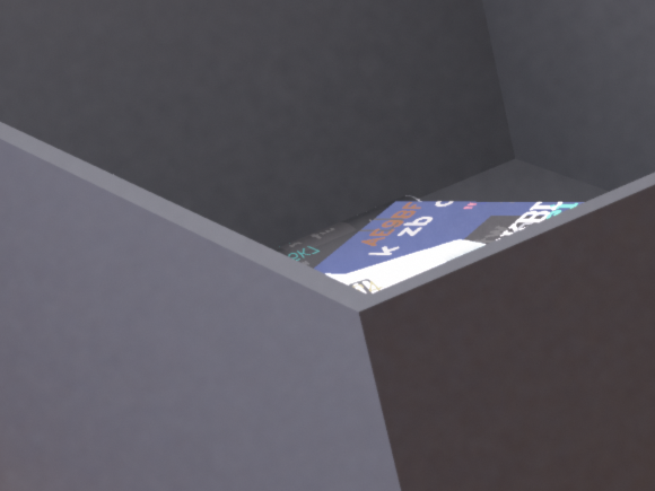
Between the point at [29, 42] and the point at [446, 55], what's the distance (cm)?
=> Looks like 24.7cm.
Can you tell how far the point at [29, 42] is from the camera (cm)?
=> Approximately 129.6cm.
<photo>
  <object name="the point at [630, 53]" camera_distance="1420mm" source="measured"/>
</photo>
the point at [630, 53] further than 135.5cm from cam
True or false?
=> True.
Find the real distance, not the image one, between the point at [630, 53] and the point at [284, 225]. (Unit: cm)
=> 23.6cm
